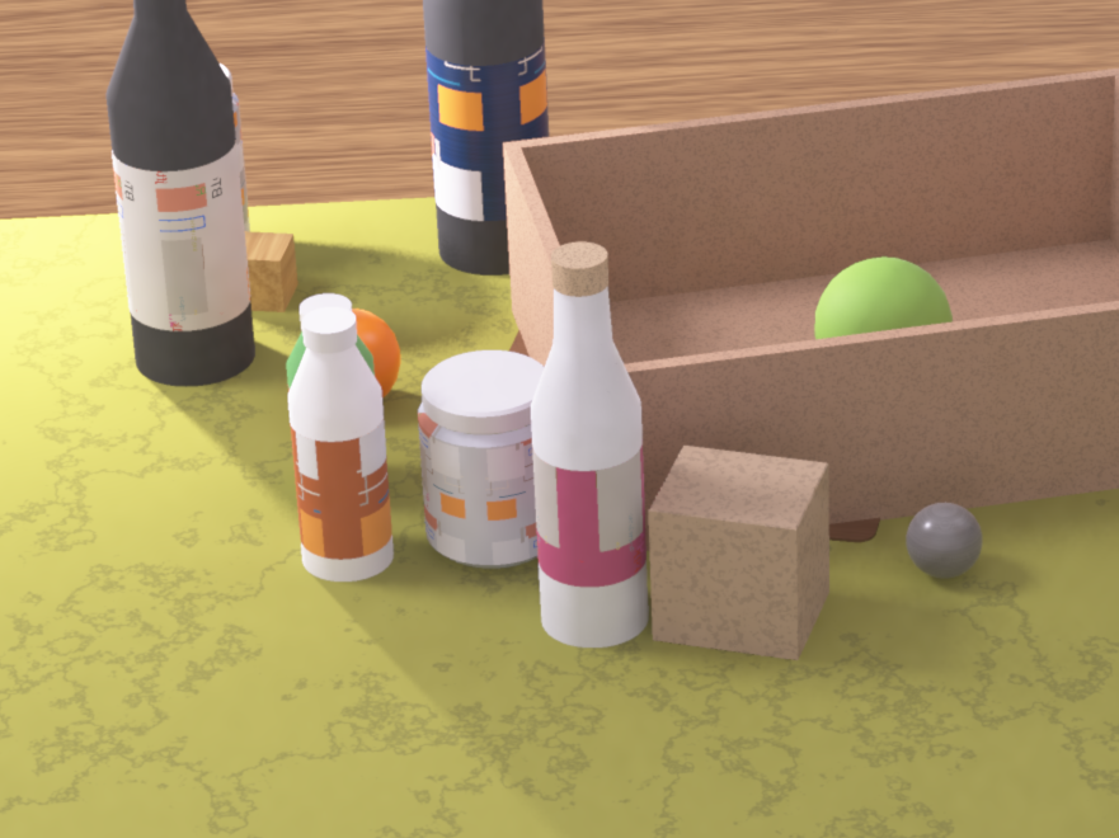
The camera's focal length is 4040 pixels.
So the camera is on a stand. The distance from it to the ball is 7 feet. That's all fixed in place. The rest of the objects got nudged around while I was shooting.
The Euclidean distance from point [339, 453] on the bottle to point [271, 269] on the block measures 1 foot.
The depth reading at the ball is 7 feet.
